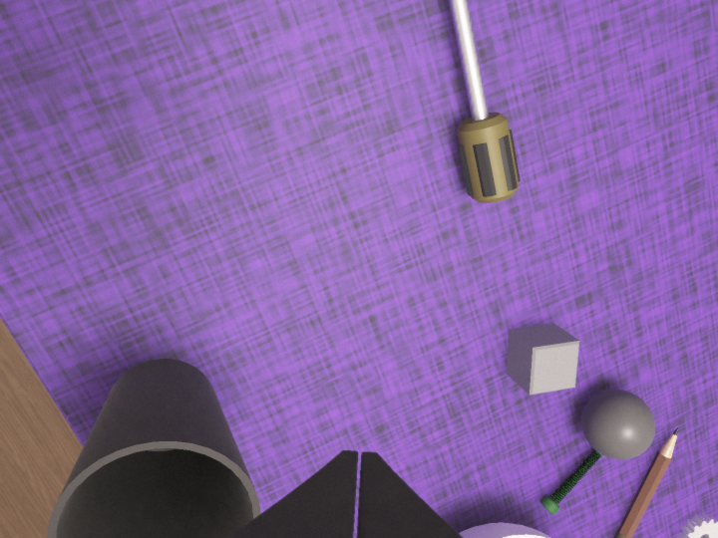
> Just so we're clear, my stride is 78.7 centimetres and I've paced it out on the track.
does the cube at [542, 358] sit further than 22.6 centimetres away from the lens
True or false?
True.
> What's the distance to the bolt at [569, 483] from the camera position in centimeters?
41.7 centimetres from the camera.
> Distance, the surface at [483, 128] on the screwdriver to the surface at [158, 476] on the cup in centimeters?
It's about 23.7 centimetres.
